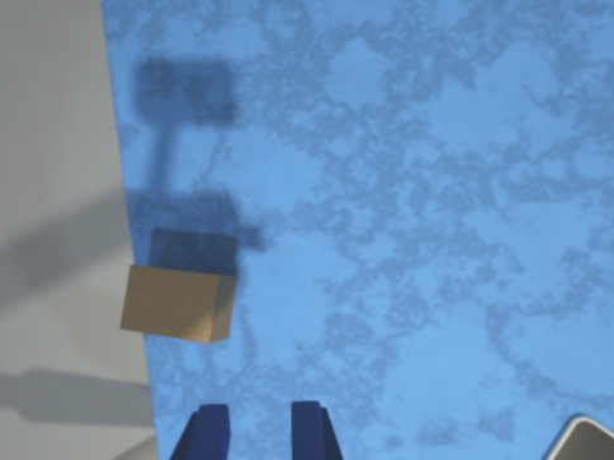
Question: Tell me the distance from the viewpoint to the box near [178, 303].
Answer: roughly 39.3 cm

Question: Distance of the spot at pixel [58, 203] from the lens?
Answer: roughly 143.6 cm

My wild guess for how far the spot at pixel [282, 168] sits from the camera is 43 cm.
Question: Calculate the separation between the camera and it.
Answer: roughly 44.9 cm

